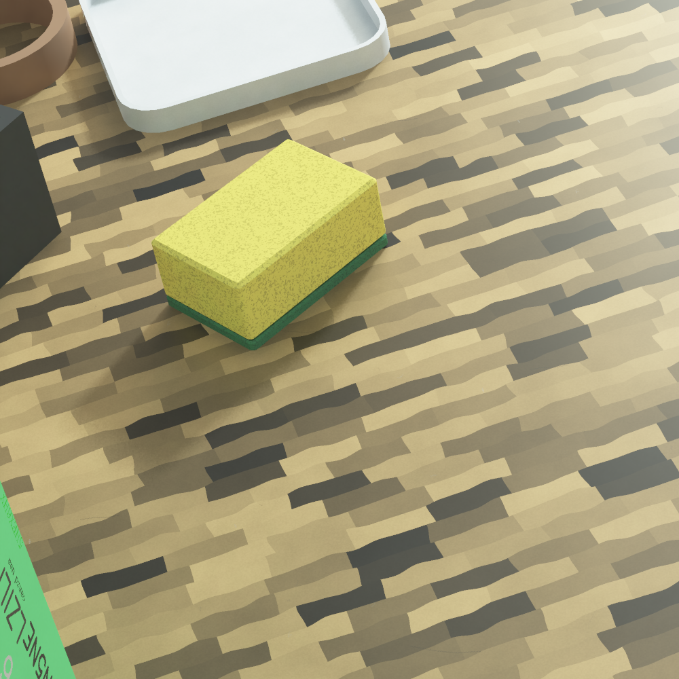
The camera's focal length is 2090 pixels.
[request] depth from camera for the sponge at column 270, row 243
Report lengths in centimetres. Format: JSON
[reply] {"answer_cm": 95.5}
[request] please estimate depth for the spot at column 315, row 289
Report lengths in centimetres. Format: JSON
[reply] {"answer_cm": 98}
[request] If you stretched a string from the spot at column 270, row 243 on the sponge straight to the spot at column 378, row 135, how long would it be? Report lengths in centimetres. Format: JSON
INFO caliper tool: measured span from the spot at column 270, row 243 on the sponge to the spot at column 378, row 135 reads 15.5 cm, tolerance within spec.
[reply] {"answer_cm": 15.5}
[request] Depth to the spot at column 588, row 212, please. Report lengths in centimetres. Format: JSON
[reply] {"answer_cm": 109.3}
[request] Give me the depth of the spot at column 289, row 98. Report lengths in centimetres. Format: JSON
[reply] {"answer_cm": 121.3}
